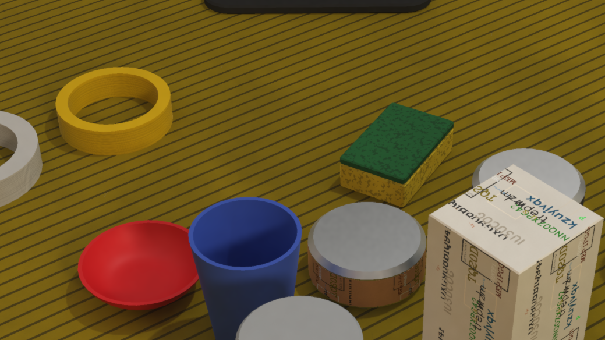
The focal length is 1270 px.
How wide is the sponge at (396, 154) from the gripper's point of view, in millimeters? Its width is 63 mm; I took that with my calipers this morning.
63 mm
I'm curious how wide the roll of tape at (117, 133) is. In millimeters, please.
95 mm
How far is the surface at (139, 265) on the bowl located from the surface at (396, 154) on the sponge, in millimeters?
219 mm
